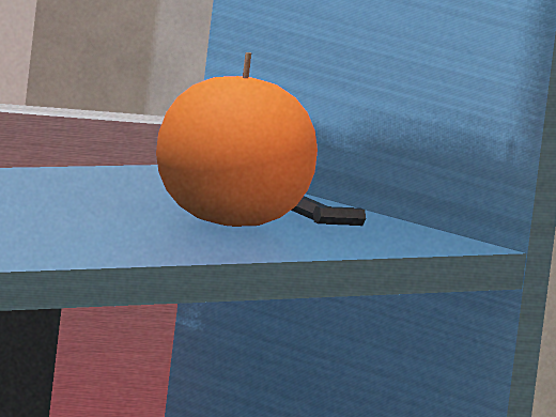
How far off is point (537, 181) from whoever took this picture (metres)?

2.34 meters.

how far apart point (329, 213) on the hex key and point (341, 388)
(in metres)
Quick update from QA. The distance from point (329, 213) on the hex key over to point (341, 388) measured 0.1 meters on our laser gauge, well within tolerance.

0.1 meters.

